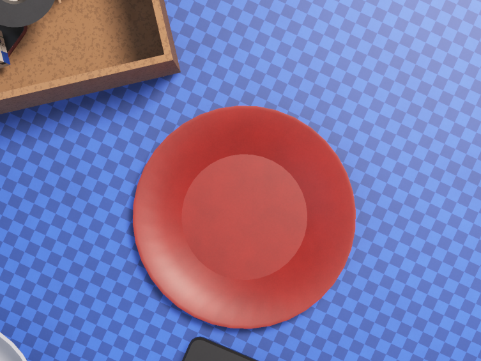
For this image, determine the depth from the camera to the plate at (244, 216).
Roughly 1.37 m.
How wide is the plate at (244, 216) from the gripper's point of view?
Roughly 0.19 m.
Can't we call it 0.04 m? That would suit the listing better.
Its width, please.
Roughly 0.19 m.
